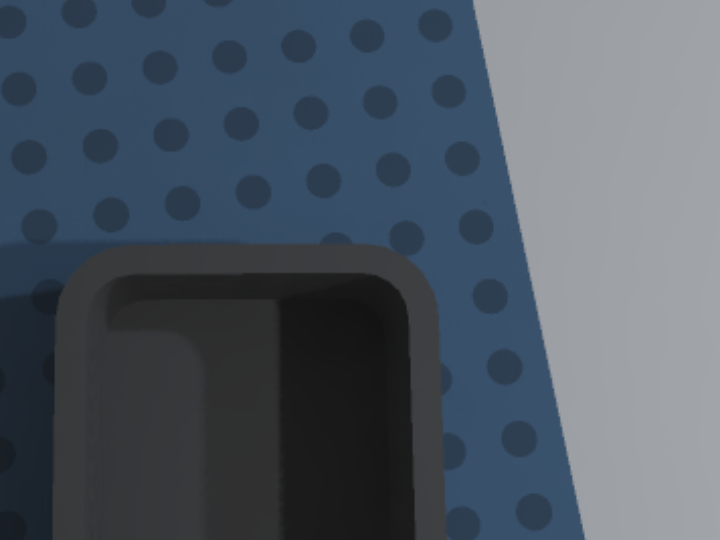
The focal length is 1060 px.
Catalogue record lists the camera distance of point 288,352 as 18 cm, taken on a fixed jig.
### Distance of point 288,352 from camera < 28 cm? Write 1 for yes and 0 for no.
1

